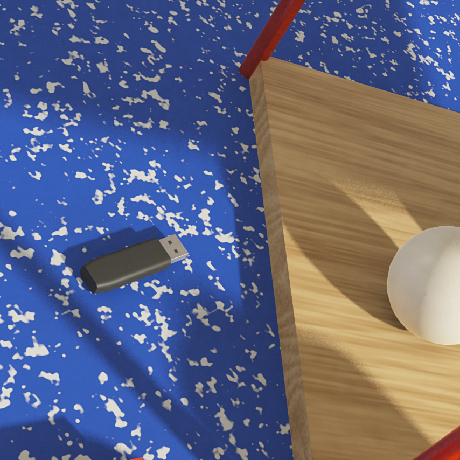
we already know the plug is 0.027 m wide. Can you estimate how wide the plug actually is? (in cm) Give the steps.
Real size ≈ 2.7 cm, as given
There's nothing to calculate: the width is 2.7 cm.
